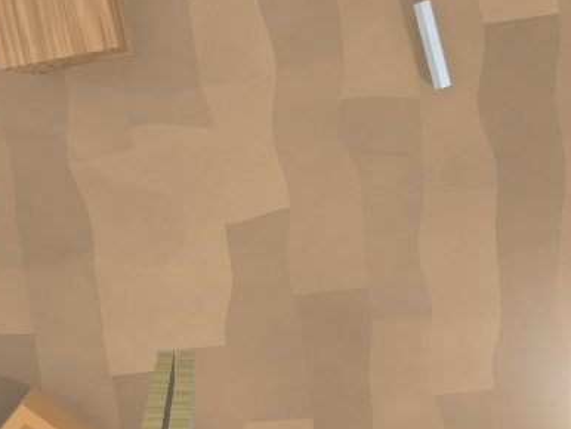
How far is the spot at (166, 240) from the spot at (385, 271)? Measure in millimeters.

Approximately 97 mm

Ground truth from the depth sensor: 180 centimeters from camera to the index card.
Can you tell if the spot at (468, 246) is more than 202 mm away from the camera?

Yes

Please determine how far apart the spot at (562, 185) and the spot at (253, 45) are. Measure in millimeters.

Approximately 145 mm

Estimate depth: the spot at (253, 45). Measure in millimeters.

Approximately 230 mm

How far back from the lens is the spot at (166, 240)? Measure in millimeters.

Approximately 243 mm

